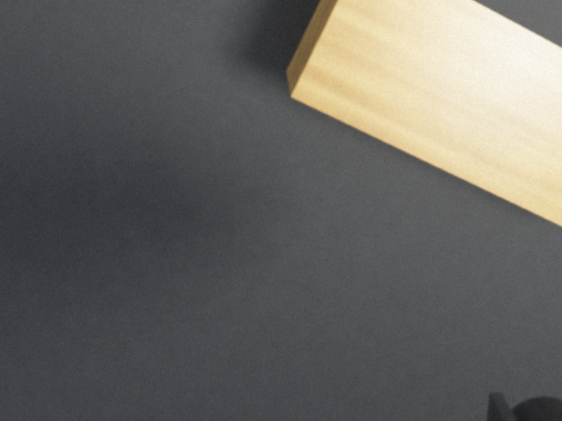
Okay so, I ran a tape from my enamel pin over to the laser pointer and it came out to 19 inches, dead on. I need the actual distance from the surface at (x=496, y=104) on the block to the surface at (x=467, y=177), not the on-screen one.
The direct distance between the surface at (x=496, y=104) on the block and the surface at (x=467, y=177) works out to 0.8 inches.
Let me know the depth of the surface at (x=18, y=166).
The camera sees the surface at (x=18, y=166) at a depth of 8.1 inches.
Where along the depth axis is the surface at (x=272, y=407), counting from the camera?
The surface at (x=272, y=407) sits 9.4 inches from the camera.
